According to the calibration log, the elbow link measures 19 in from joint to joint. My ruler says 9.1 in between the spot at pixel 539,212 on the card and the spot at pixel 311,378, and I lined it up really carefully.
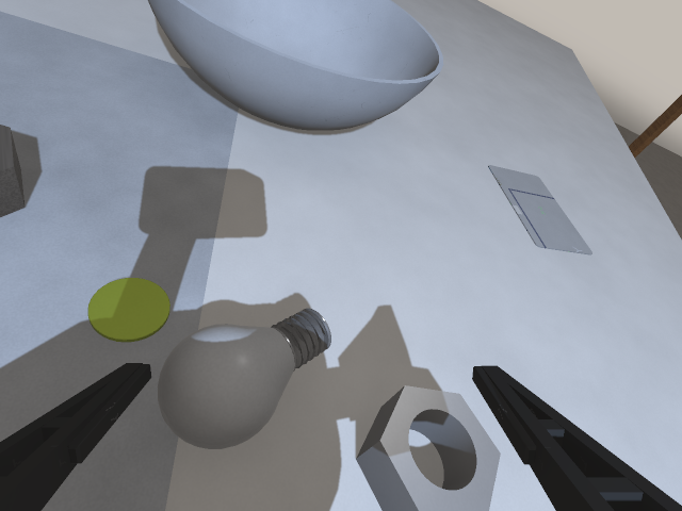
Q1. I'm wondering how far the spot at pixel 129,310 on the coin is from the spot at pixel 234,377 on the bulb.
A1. Straight line: 2.4 in.

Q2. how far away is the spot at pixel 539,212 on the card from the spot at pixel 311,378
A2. It comes to 9.1 in.

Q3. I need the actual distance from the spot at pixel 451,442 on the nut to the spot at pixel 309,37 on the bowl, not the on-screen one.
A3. 11.7 in

